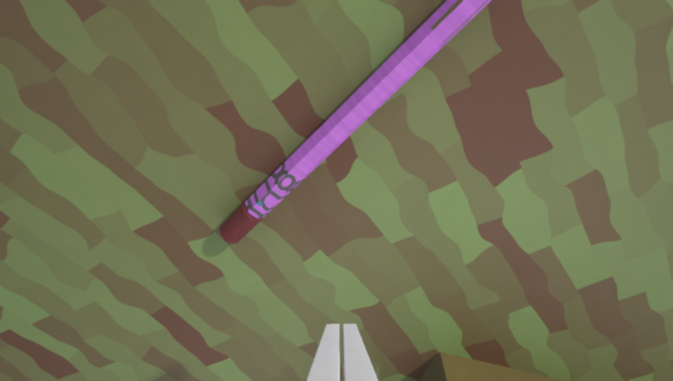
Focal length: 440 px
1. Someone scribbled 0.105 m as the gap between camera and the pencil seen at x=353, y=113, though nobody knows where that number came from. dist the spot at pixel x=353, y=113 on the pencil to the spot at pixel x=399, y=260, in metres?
0.056
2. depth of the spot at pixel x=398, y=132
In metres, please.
0.118
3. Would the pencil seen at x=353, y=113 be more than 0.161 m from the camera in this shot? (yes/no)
no
